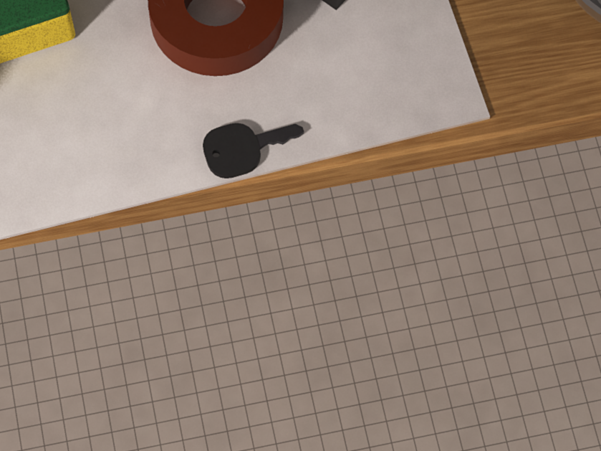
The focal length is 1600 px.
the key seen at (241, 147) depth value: 31.3 inches
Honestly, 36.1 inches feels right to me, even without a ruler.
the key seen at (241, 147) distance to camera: 31.3 inches
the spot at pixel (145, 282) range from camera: 62.2 inches
